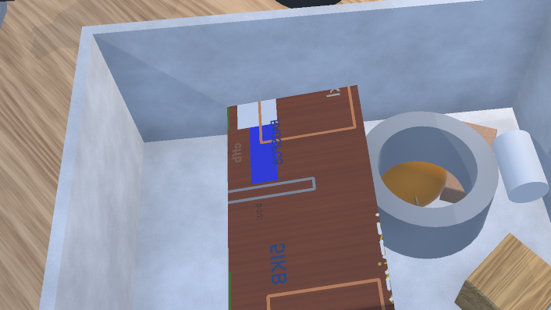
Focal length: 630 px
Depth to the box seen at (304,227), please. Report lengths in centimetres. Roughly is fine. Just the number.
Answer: 38
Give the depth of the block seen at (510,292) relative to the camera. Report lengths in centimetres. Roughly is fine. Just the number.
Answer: 49
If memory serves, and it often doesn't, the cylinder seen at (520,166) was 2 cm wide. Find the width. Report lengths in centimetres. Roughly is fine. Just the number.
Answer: 3
